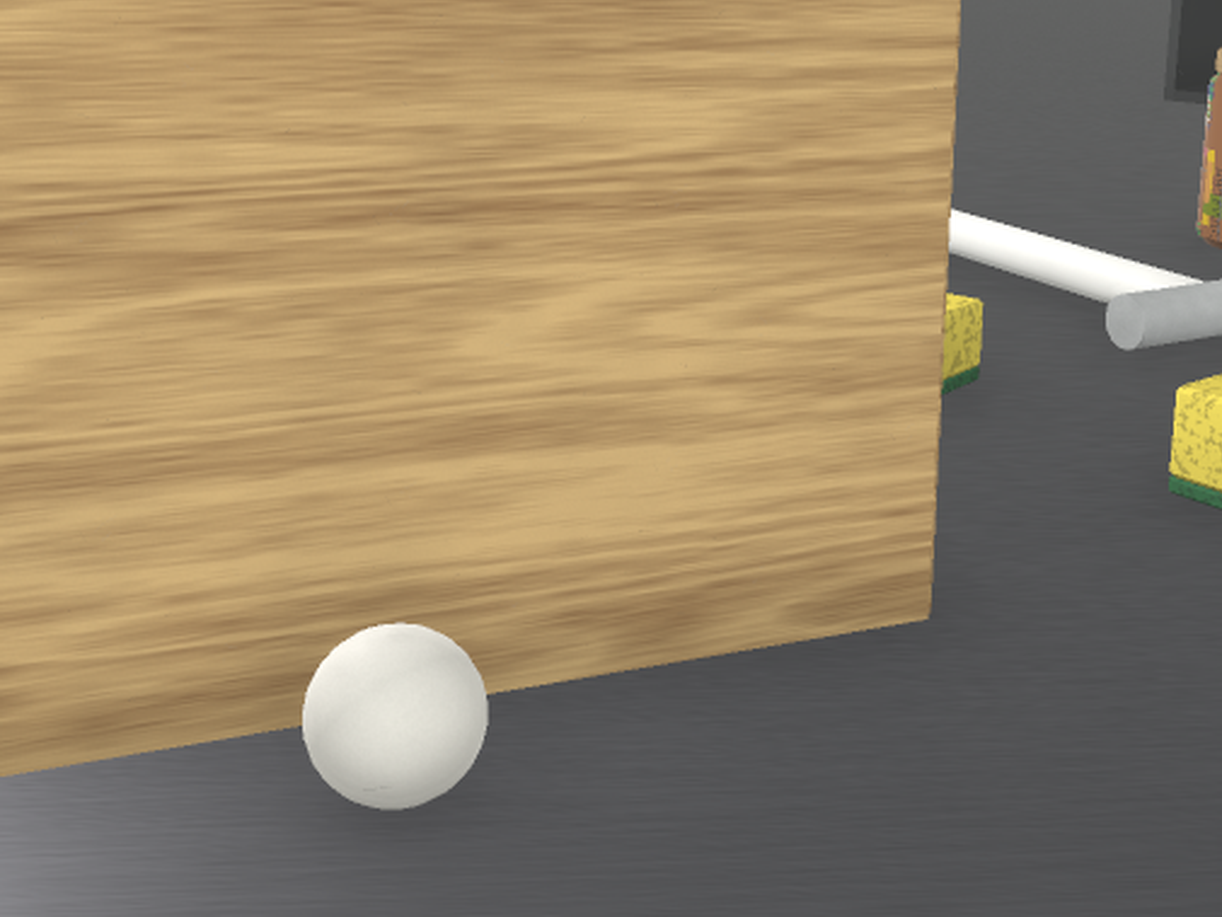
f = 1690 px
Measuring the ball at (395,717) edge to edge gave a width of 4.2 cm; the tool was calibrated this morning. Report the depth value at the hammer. The camera is 88.6 cm from the hammer.
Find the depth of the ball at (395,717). 38.4 cm from the camera.
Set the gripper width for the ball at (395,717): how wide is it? 4.2 cm wide.
